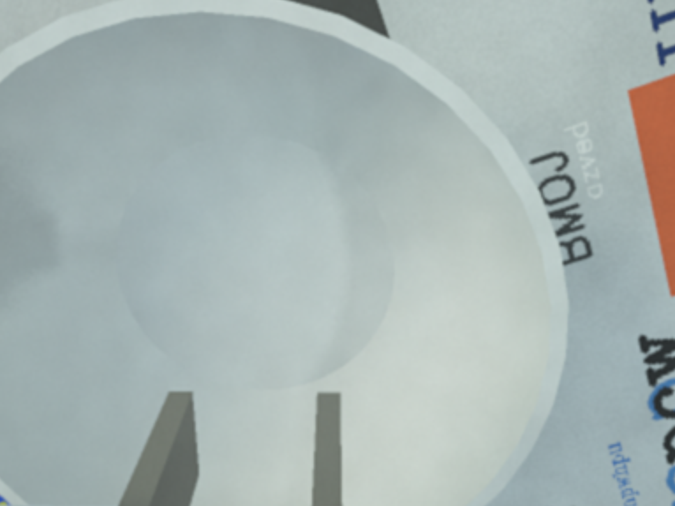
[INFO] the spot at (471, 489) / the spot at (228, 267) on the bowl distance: 0.07m
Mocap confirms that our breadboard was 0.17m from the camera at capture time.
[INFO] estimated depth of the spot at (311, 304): 0.145m
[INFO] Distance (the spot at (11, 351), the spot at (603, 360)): 0.138m
